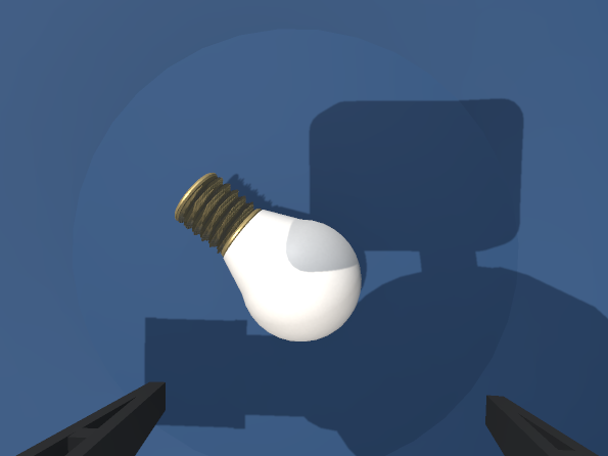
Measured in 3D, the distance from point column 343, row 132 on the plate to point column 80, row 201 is 86 mm.
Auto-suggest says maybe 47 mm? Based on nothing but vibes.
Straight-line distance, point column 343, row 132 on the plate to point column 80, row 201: 86 mm.
